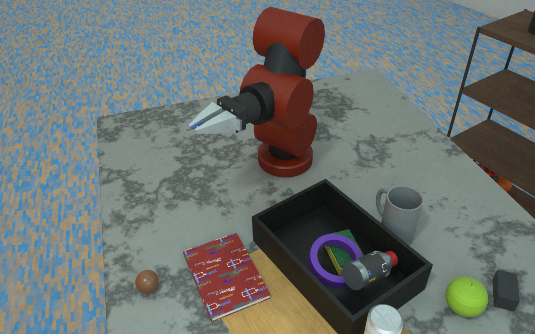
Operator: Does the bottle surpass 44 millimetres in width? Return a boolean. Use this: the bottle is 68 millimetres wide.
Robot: True
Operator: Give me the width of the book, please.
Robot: 167 millimetres.
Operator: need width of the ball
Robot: 60 millimetres.
